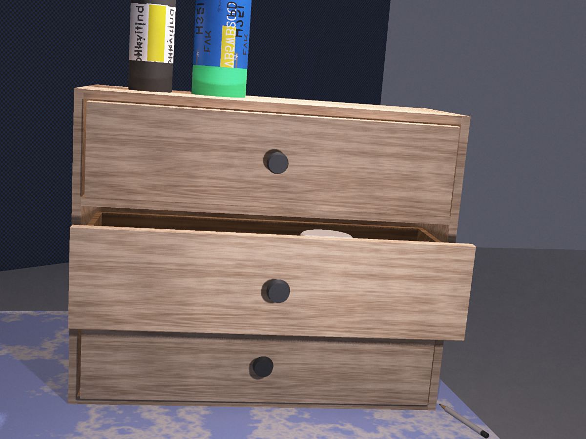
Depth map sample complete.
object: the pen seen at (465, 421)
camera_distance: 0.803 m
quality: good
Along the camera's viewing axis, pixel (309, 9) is 4.523 m out.
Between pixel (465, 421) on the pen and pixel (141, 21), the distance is 0.546 m.
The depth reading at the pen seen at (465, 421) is 0.803 m.
